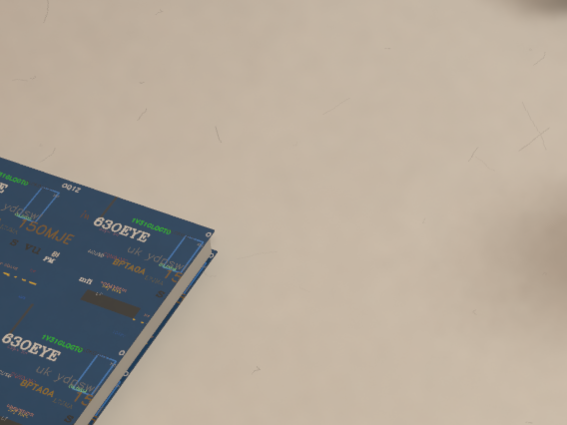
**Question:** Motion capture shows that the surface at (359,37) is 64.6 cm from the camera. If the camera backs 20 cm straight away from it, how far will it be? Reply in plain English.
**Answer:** That comes to 84.6 cm.

